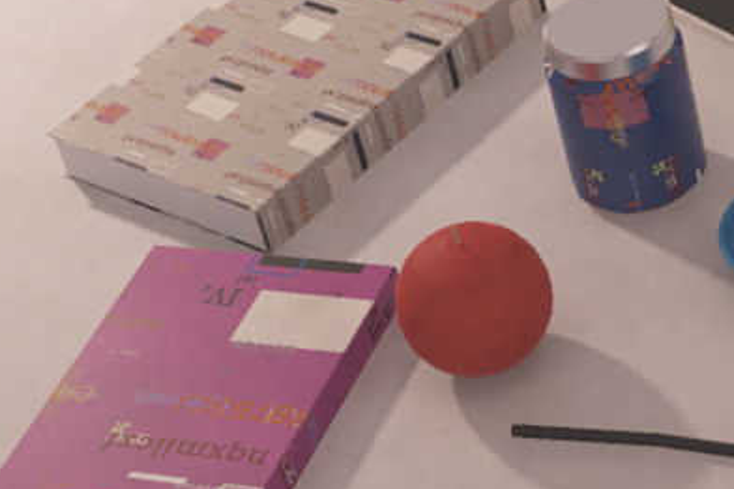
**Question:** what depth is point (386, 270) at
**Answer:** ~1.46 meters

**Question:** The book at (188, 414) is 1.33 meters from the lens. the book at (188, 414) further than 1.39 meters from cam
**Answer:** no

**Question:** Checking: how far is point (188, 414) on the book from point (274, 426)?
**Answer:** ~0.05 meters

